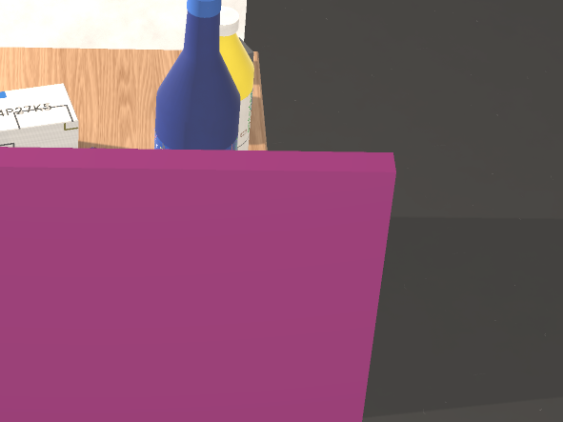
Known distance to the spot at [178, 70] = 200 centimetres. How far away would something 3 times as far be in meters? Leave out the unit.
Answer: 6
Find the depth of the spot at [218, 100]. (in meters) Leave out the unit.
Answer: 2
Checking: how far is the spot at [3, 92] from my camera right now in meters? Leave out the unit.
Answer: 2.21
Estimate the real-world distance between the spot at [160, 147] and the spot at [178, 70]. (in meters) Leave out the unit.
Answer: 0.08
